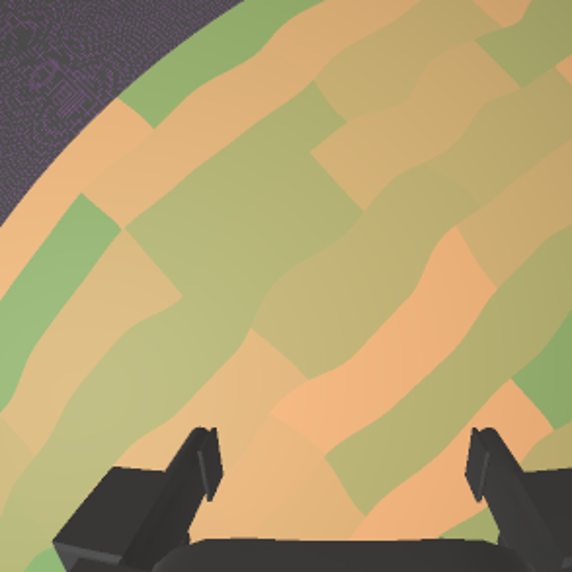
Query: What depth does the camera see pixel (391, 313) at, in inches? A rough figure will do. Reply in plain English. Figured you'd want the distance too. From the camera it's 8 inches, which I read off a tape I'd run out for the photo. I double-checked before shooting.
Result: I'll go with the given 8 inches.
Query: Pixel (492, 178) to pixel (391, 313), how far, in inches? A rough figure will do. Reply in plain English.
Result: It comes to 4 inches.
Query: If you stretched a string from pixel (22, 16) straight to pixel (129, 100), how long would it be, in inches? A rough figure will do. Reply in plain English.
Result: It comes to 74 inches.
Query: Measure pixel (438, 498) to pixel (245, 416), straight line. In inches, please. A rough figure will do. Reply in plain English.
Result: I get 4 inches.
